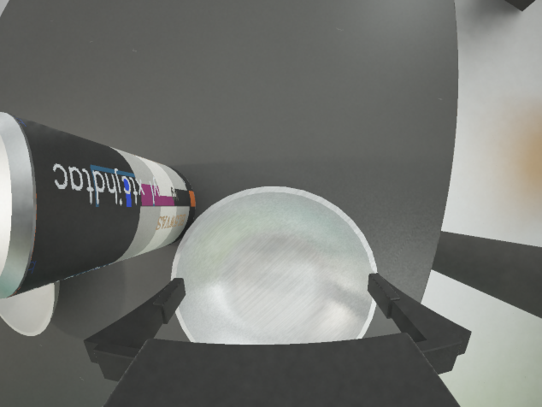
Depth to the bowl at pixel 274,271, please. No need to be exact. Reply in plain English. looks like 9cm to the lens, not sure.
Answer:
Looks like 17cm.
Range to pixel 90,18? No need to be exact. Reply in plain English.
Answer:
It's roughly 19cm from the lens.
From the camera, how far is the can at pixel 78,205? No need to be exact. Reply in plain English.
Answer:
6cm, roughly.
